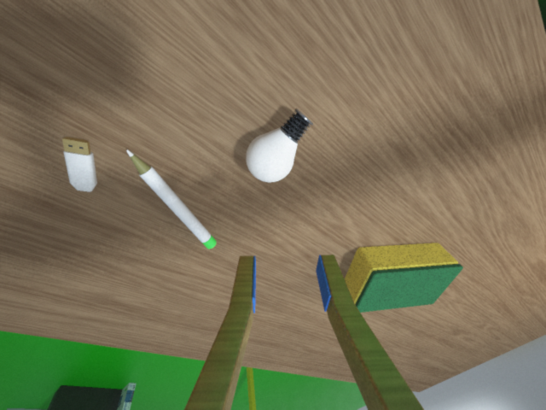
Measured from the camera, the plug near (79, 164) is 0.166 metres away.
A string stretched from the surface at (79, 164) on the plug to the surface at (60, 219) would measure 0.065 metres.
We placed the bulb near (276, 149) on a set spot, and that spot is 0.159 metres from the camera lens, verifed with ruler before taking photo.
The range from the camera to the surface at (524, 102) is 0.205 metres.
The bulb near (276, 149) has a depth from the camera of 0.159 metres.
